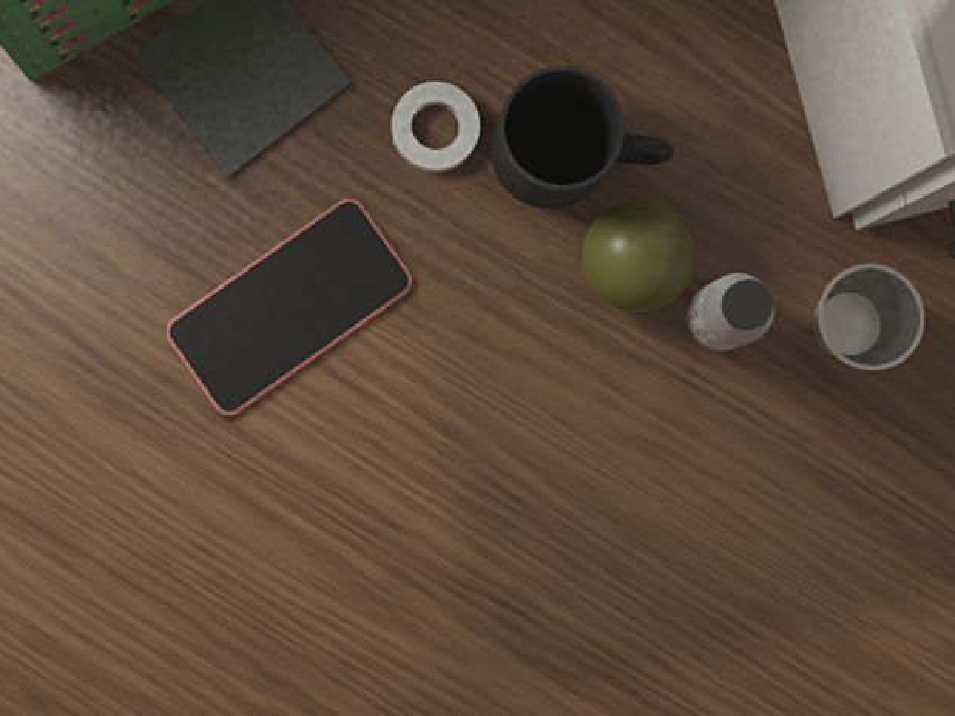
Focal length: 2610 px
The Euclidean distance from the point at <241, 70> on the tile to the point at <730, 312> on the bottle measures 0.36 m.
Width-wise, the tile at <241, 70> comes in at 0.1 m.
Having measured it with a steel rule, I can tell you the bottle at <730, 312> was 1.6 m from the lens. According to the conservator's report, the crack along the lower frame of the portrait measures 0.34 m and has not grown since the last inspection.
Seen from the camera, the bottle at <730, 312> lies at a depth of 1.6 m.
